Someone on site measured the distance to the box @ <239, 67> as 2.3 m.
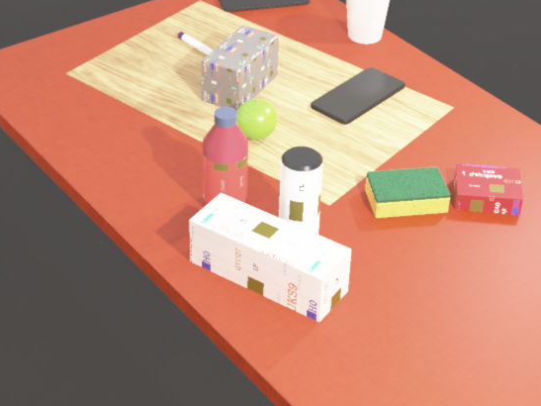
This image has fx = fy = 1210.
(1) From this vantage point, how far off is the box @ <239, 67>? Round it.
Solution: 2.3 m
